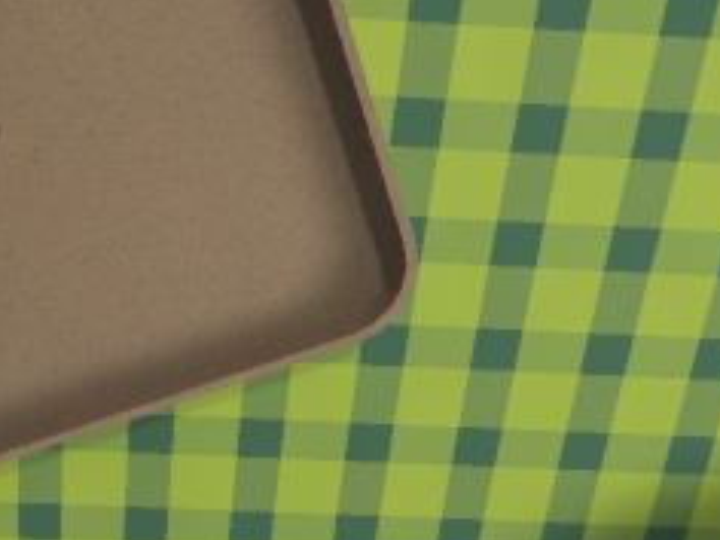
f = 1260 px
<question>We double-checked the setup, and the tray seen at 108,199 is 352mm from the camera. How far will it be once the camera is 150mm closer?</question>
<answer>It works out to 202mm.</answer>
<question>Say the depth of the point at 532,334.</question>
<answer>The camera is 393mm from the point at 532,334.</answer>
